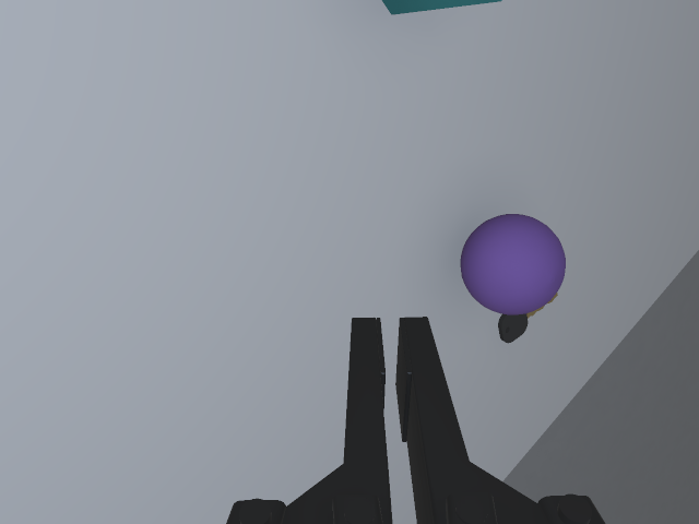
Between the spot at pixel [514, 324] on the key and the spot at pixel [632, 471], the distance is 223.5 cm.
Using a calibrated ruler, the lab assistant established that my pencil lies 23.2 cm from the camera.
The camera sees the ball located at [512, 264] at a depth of 28.9 cm.
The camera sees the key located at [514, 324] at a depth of 37.5 cm.
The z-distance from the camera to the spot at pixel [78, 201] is 21.6 cm.
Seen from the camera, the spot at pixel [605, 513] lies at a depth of 219.1 cm.
